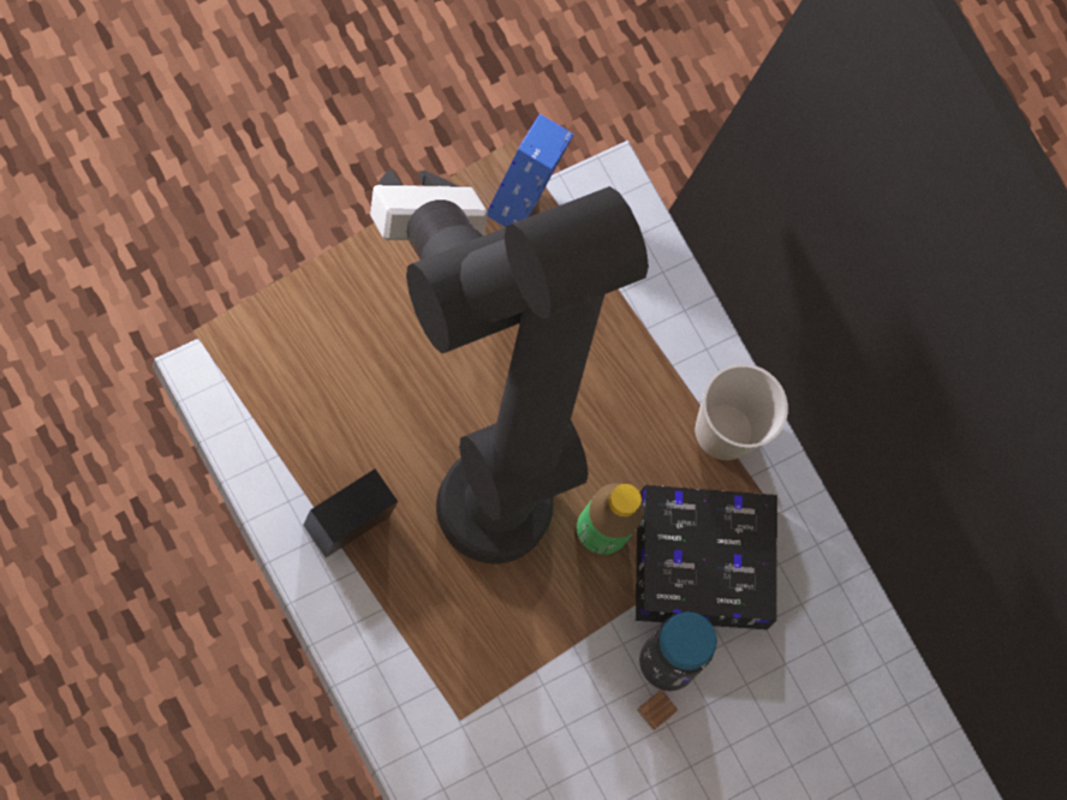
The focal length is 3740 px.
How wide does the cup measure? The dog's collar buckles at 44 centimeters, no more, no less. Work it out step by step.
Distance ≈ 379.5 cm
Endpoints: (696, 431), (780, 387)
Apparent size = √((780 - 696)² + (431 - 387)²) = 95 px
Physical size = distance × apparent size / focal length = 379.5 × 95 / 3740 = 9.6 cm
